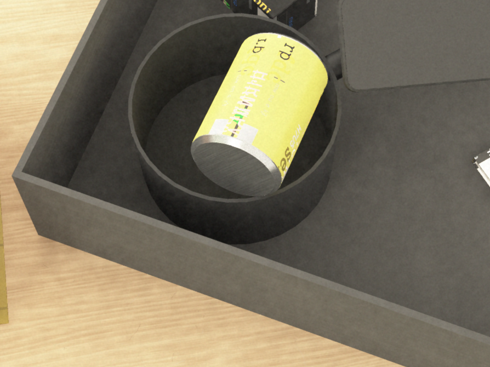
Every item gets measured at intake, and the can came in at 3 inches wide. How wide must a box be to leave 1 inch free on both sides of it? 5 inches.
